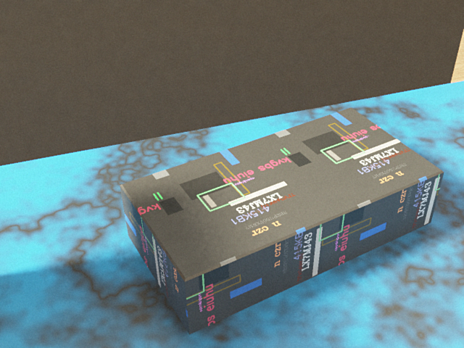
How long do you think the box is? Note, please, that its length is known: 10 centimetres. 10 centimetres
